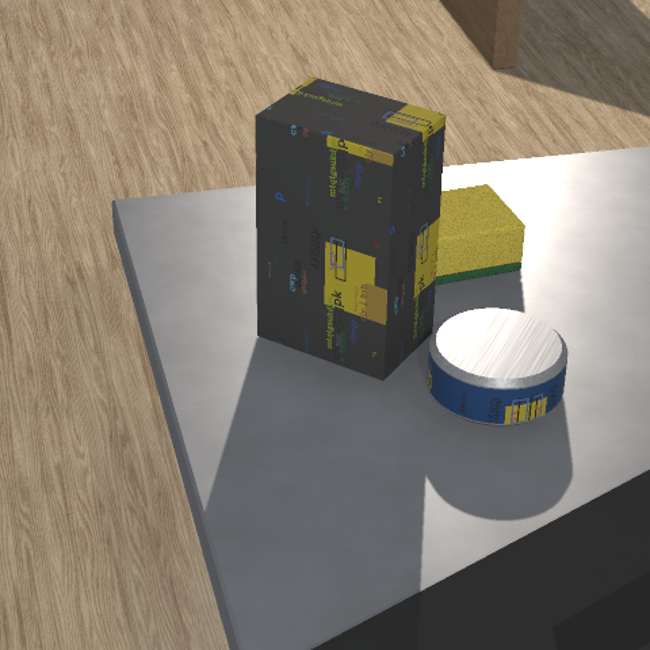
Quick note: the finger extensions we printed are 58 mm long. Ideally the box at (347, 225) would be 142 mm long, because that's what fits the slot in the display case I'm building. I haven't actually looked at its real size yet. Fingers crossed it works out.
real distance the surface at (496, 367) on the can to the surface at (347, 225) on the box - 123 mm
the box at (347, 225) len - 172 mm
